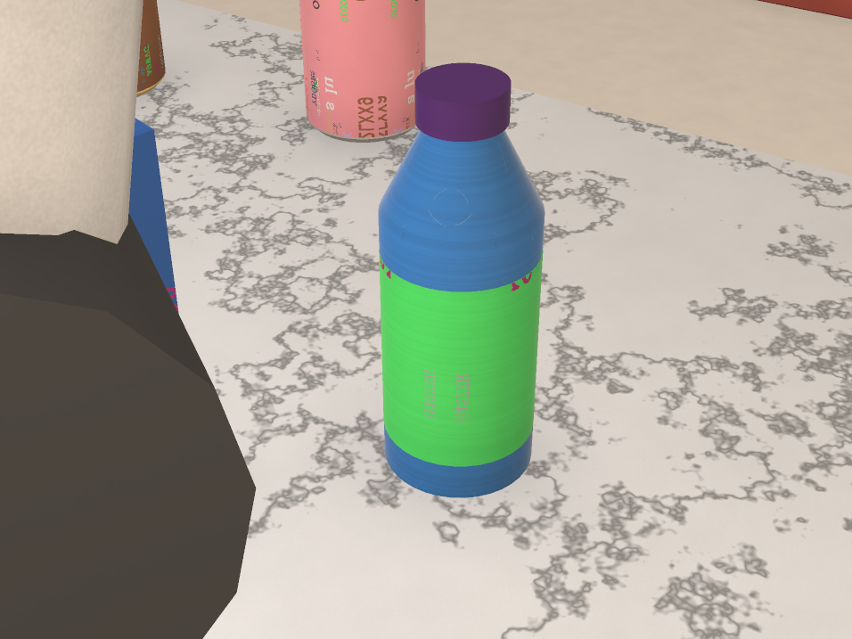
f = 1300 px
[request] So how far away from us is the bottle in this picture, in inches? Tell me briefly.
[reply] Roughly 16.5 inches.
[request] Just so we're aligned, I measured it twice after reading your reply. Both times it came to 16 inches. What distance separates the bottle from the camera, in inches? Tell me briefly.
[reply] That's 16 inches.
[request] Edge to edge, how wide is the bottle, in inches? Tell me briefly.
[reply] 2 inches
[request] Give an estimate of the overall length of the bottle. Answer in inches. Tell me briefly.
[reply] 5.9 inches.
